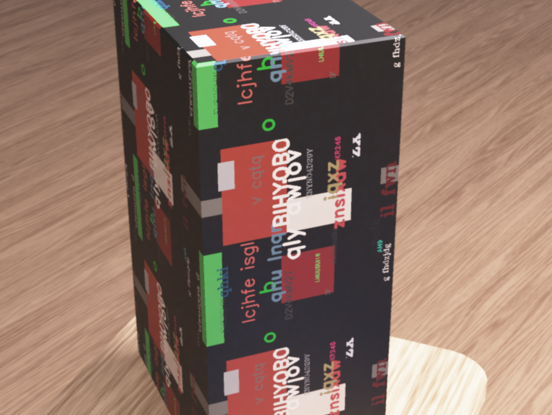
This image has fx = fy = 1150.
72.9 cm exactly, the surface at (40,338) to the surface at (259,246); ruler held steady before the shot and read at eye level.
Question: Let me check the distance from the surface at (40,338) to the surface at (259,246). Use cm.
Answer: 72.9 cm, as you mentioned.

